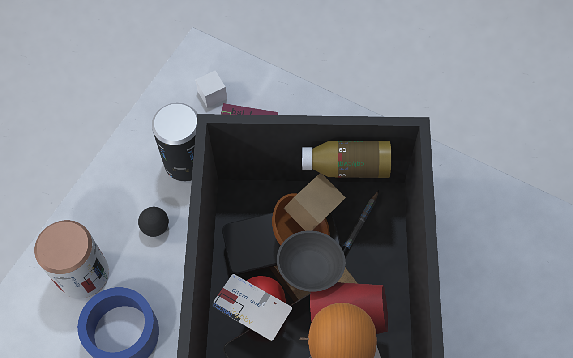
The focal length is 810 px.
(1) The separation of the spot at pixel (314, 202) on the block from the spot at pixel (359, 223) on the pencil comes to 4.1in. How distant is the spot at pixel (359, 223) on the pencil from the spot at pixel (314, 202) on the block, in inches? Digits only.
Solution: 4.1
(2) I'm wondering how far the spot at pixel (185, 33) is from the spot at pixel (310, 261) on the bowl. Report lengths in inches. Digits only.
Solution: 44.9
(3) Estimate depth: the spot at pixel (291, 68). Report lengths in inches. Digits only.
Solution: 70.9
